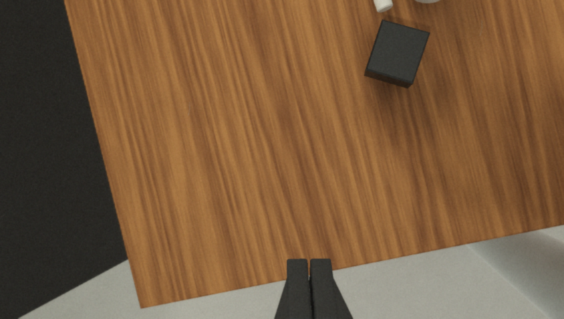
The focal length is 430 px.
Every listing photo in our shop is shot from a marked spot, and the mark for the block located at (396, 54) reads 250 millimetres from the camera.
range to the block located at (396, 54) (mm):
250
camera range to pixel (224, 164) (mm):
295
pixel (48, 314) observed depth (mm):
846
